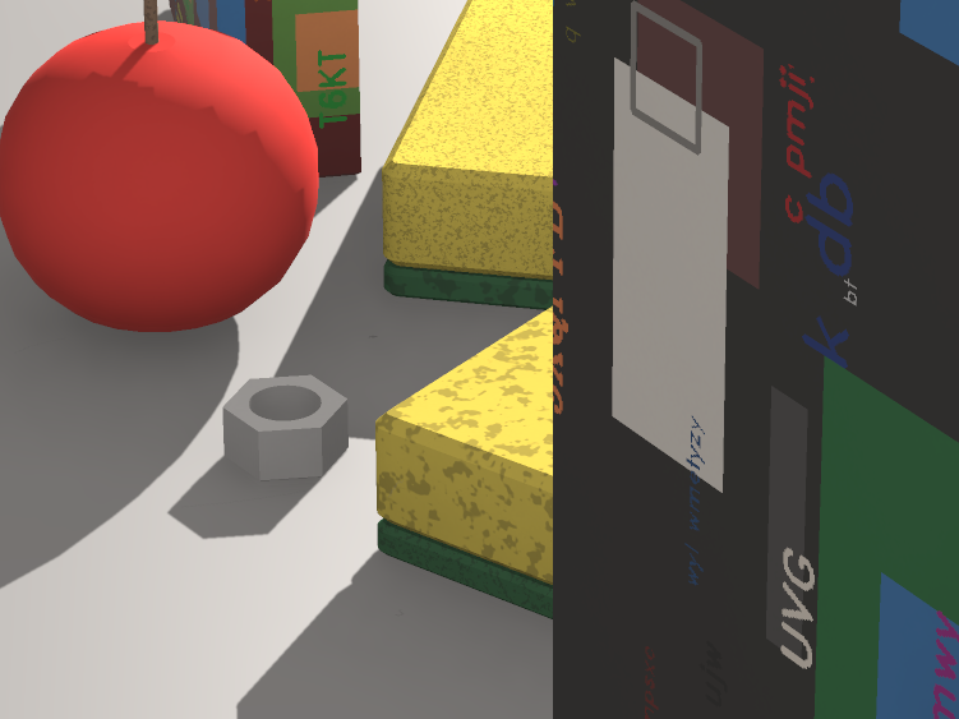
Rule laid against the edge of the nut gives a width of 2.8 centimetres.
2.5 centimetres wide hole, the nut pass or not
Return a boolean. False
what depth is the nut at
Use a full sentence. In camera coordinates, the nut has a depth of 114.7 centimetres.
